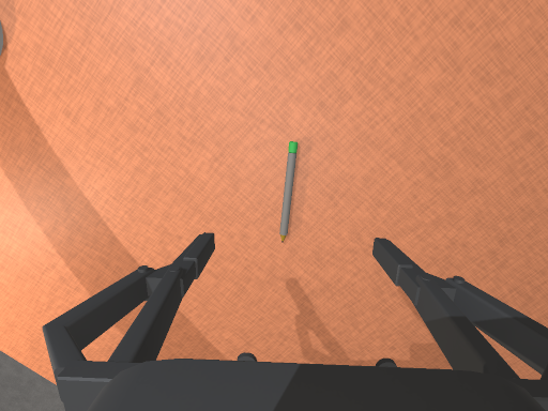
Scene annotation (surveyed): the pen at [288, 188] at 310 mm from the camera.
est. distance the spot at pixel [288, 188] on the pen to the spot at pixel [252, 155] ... 58 mm
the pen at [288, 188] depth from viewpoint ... 310 mm
